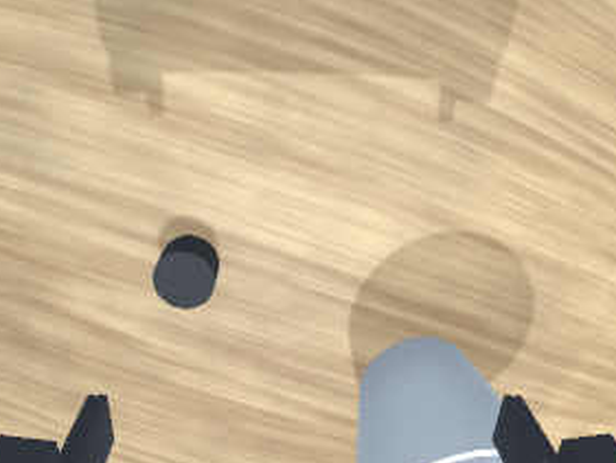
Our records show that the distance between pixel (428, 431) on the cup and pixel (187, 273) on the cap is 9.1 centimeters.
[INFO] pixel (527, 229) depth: 19.6 centimeters
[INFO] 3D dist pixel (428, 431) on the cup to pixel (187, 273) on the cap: 9.1 centimeters
